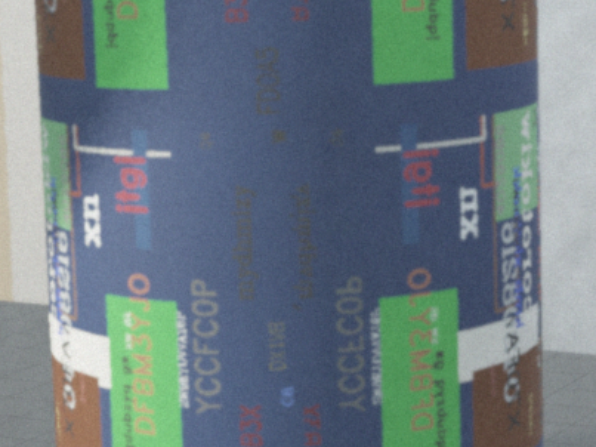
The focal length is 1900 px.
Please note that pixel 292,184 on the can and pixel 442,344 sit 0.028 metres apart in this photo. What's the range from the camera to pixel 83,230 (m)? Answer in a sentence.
Pixel 83,230 sits 0.237 metres from the camera.
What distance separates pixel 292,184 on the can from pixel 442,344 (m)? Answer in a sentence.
The vector from pixel 292,184 on the can to pixel 442,344 has a length of 0.028 metres.
